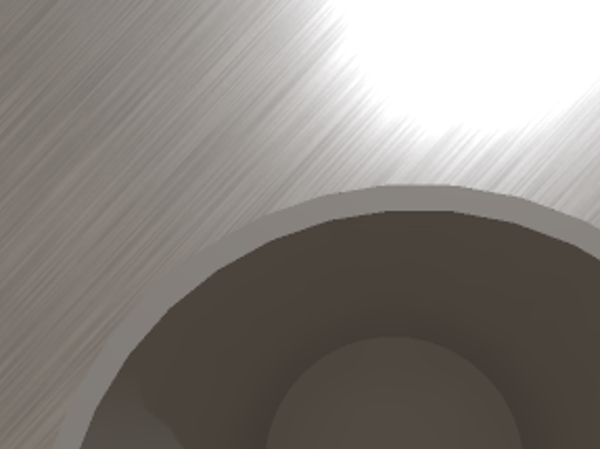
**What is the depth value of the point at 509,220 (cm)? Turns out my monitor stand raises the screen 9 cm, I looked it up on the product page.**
10 cm

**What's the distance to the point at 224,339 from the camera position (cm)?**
12 cm

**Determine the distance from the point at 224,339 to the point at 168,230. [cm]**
8 cm

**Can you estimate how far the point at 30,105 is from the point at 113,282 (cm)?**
5 cm

